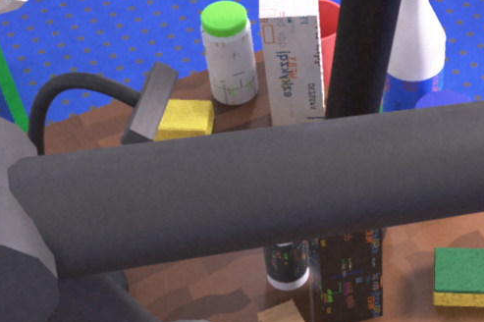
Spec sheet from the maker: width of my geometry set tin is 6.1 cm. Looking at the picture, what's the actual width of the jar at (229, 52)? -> About 6.2 cm.
